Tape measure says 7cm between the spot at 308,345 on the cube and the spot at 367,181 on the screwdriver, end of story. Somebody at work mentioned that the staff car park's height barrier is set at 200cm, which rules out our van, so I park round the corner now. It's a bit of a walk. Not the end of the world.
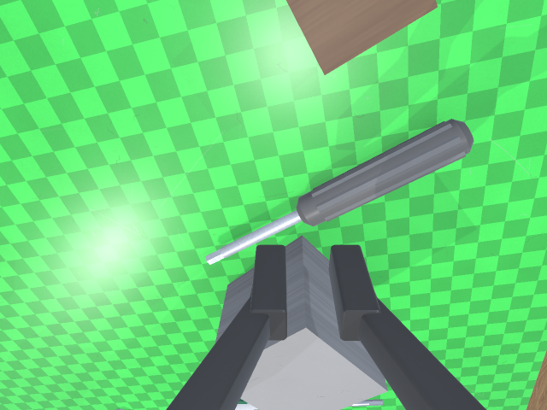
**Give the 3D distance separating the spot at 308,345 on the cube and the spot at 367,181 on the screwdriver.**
Straight line: 7cm.

